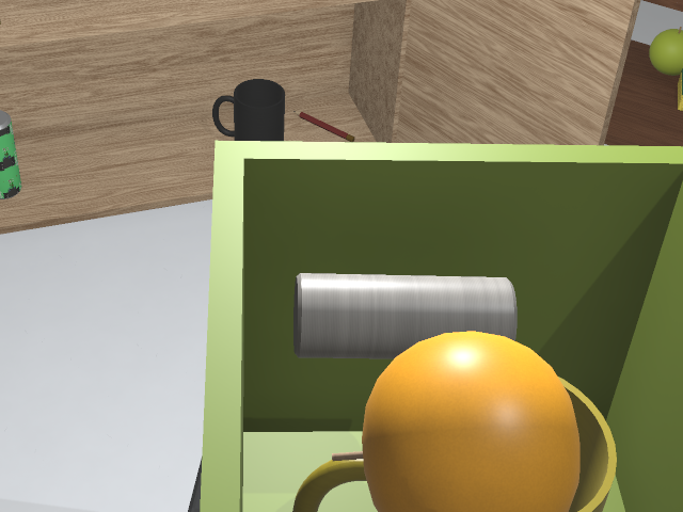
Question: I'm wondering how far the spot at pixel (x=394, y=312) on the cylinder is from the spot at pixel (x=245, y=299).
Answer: 89 mm.

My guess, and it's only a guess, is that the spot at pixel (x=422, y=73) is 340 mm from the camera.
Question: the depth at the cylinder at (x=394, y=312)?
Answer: 451 mm.

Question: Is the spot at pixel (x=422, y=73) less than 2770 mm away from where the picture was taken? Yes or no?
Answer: Yes.

